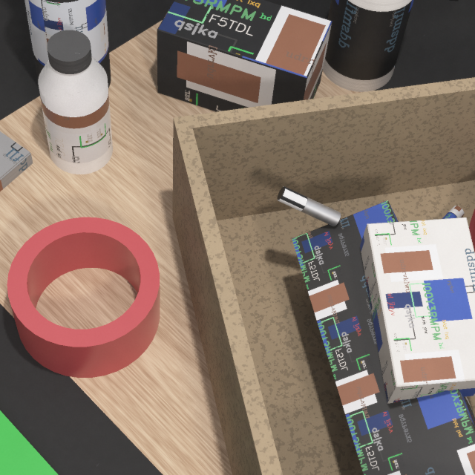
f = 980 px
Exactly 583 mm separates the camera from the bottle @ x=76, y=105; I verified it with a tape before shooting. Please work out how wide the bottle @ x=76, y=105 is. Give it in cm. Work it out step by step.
Distance: about 58.3 cm (your figure)
Endpoints: (41, 105), (108, 99)
Apparent size = sqrt((108 - 41)^2 + (105 - 99)^2) = 67 px
Real size = distance * apparent size / focal length = 58.3 * 67 / 980 = 4.0 cm
